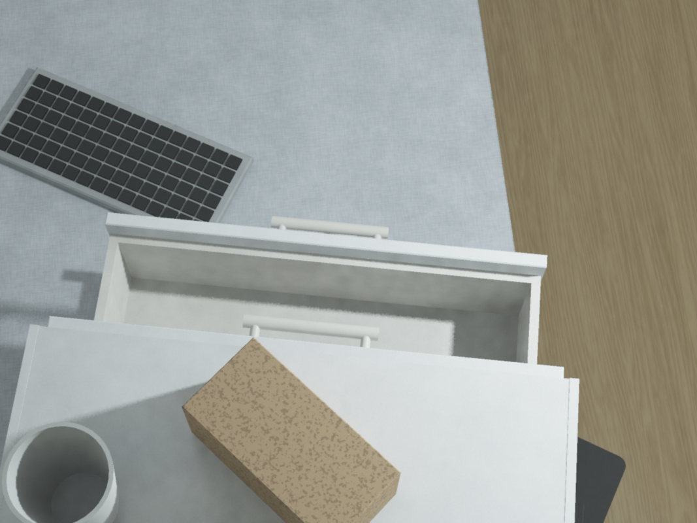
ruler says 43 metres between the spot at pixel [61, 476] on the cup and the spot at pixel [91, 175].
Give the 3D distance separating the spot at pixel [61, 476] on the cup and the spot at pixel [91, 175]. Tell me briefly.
I think there's been a mix-up: it looks like 0.678 metres, not 43 metres.
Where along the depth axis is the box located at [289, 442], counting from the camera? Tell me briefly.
I'd estimate 0.854 metres.
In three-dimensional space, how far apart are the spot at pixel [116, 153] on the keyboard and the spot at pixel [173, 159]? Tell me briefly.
Approximately 0.069 metres.
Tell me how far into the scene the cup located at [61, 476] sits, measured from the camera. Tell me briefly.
Its depth is about 0.902 metres.
